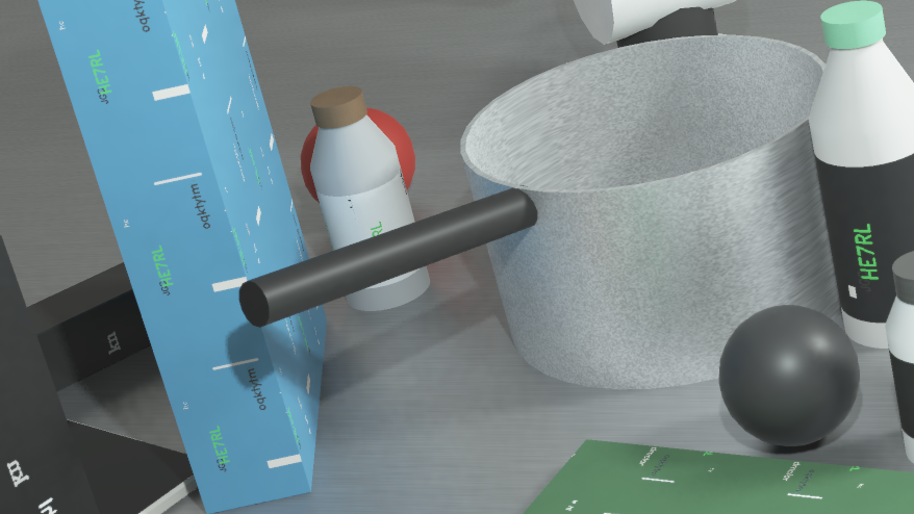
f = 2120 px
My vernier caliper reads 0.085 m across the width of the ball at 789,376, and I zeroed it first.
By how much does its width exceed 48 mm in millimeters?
37 mm.
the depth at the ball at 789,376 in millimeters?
1271 mm.
